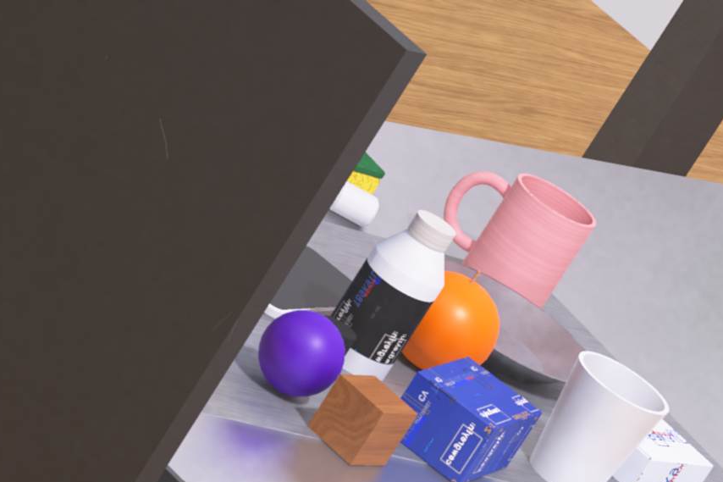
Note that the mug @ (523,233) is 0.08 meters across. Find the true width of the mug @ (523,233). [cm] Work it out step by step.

True size = 8.0 cm (given)
So the width is 8.0 cm.
